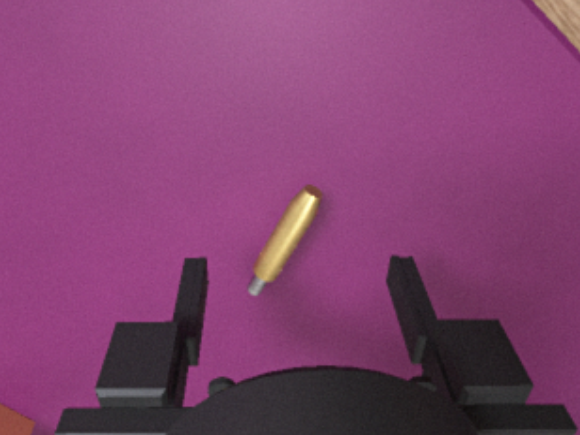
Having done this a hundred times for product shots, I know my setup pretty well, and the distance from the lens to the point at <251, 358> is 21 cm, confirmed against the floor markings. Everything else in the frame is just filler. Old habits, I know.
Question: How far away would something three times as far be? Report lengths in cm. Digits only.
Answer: 63

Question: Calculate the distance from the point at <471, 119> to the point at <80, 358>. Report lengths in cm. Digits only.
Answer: 17.9

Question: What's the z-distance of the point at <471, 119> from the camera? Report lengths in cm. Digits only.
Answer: 13.9

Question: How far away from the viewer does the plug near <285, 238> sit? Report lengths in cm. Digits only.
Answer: 15.3

